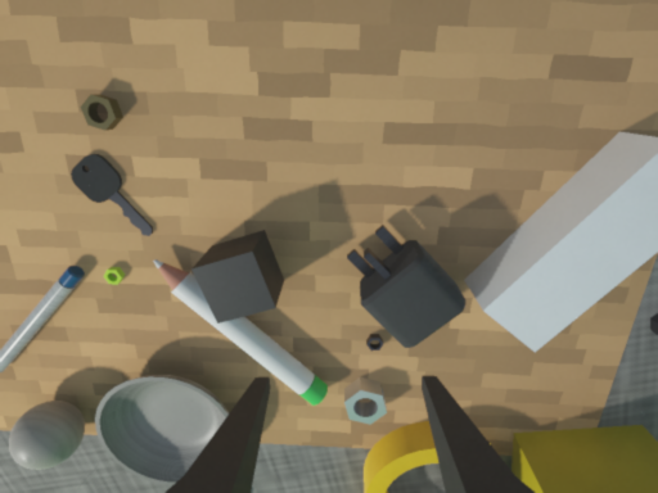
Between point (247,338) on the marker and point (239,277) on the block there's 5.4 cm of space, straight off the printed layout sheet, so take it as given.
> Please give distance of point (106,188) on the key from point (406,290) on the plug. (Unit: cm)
Straight line: 17.8 cm.
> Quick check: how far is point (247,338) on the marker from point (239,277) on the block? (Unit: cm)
I get 5.4 cm.
